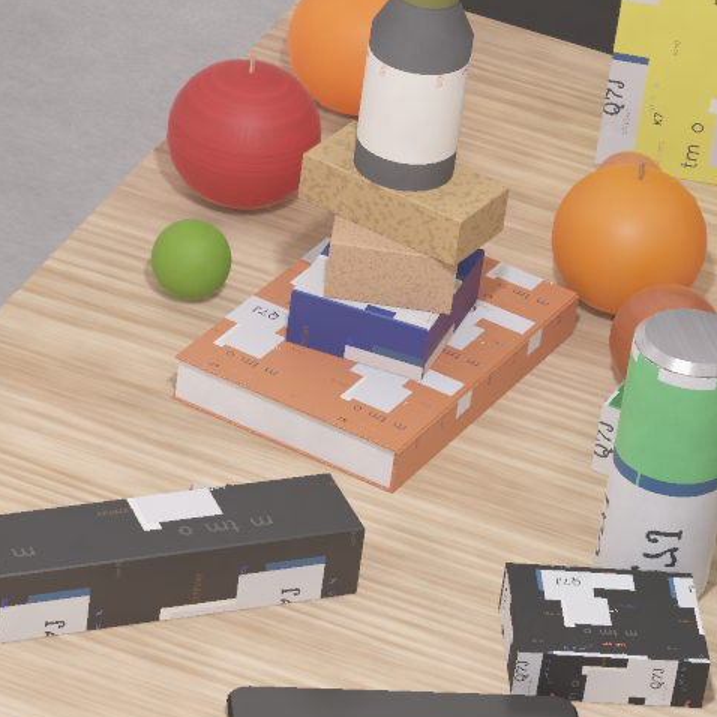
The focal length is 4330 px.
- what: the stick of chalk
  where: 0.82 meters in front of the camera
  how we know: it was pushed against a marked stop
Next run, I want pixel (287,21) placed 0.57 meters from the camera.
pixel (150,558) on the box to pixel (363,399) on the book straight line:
0.19 meters.
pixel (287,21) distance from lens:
2.4 meters.
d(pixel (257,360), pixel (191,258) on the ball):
0.08 meters.
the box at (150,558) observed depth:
1.9 meters.
